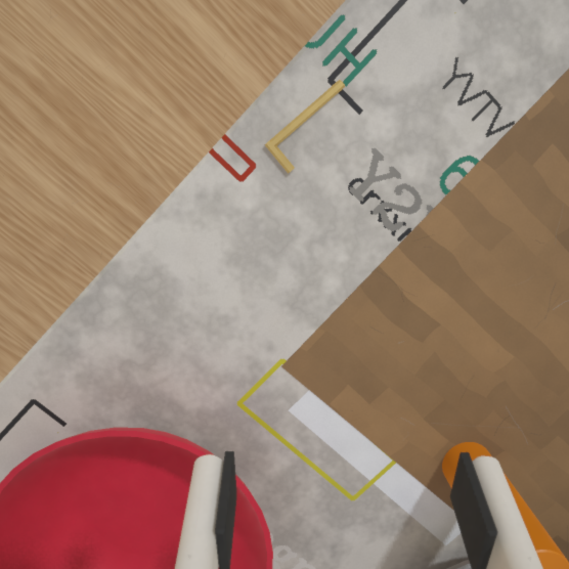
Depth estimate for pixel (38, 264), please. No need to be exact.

123 cm, roughly.

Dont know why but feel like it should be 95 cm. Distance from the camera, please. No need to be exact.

123 cm, roughly.

